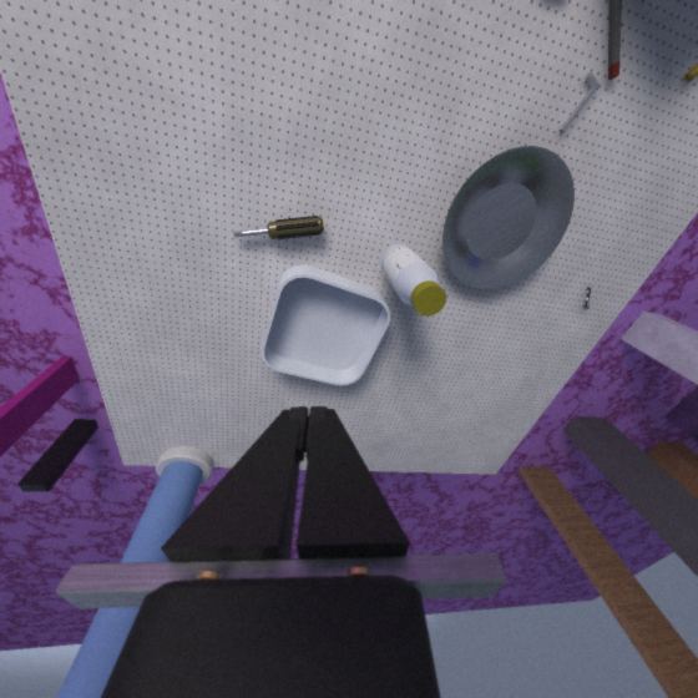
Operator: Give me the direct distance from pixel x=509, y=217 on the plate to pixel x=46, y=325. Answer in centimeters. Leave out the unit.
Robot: 155.6
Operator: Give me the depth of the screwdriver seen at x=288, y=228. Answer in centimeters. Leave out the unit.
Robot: 31.4
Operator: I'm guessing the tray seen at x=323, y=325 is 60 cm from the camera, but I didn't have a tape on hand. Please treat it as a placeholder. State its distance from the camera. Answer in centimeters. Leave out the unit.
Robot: 40.3
